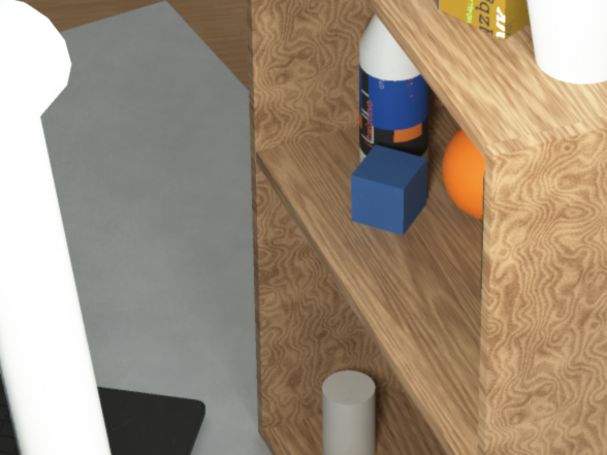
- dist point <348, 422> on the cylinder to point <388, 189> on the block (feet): 0.9
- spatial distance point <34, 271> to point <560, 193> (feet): 1.1
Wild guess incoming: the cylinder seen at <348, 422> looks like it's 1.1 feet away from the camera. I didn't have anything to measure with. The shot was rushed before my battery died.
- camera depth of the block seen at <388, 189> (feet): 7.9
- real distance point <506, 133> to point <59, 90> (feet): 0.9
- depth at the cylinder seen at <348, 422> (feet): 8.6
